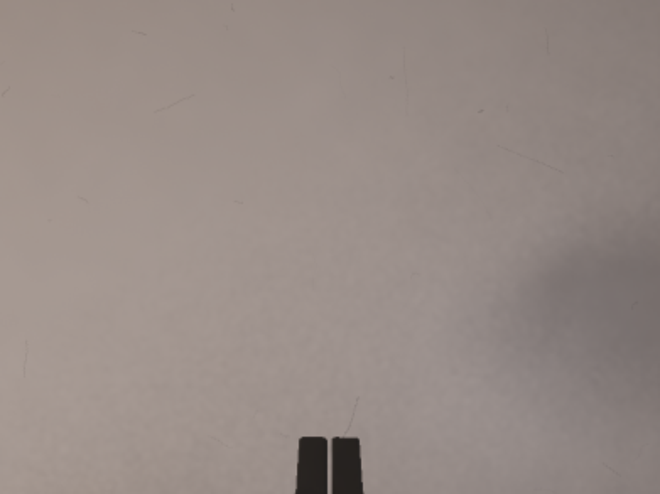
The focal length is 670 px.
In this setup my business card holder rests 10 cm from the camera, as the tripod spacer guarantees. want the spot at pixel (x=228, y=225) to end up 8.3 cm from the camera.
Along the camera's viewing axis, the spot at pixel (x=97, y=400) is 20.5 cm out.
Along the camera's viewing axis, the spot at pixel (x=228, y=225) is 22.9 cm out.
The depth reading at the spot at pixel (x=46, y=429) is 20.1 cm.
